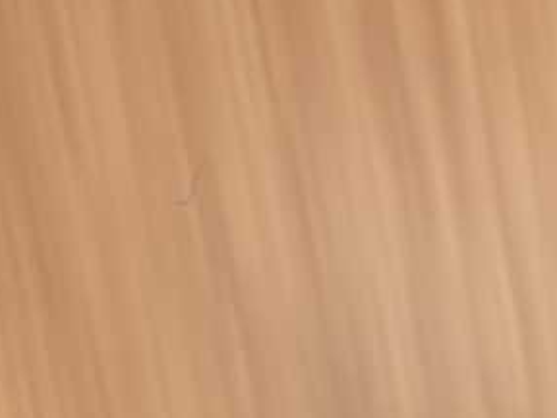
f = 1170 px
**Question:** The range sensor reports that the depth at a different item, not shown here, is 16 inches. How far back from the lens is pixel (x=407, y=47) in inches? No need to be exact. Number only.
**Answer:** 10

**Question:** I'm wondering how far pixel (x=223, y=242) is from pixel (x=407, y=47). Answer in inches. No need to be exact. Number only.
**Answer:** 2

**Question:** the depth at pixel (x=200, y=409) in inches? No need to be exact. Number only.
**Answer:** 10

